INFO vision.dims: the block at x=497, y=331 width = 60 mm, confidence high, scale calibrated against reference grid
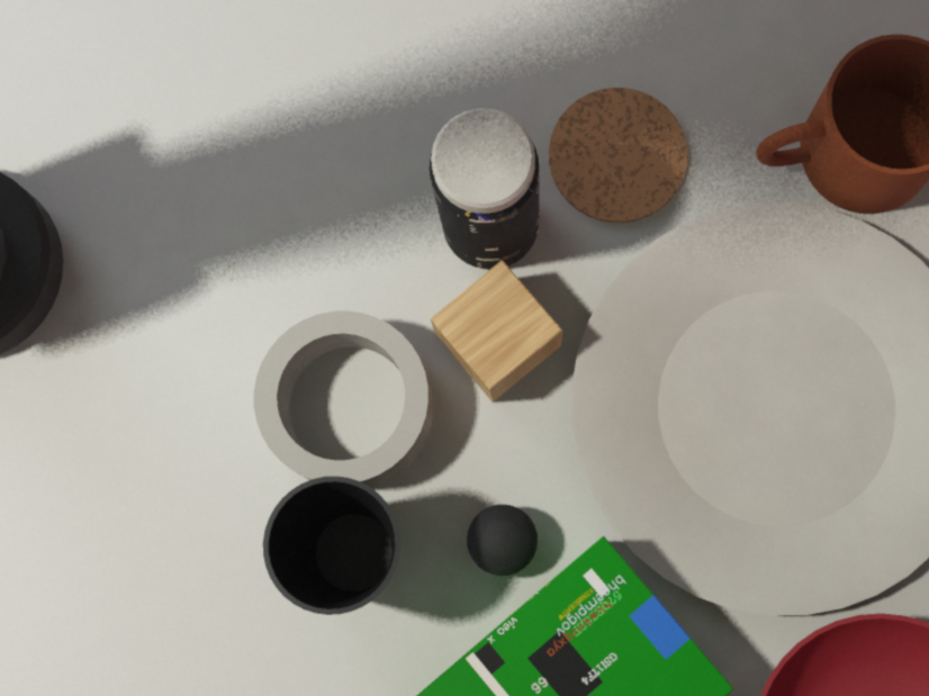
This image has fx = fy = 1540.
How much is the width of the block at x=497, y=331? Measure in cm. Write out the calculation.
Real size = 6.0 cm (given)
No estimate is needed, so the answer is 6.0 cm.
